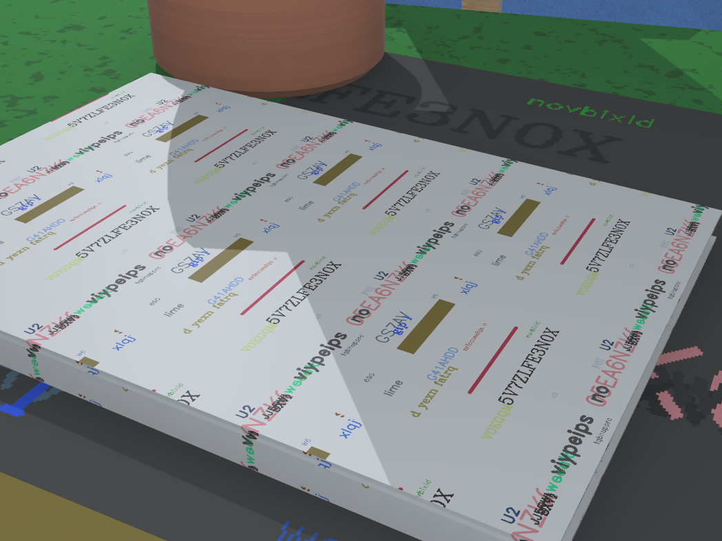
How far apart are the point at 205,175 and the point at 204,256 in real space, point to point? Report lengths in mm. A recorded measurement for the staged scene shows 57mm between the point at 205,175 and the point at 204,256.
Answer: 57mm
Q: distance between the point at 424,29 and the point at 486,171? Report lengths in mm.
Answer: 199mm
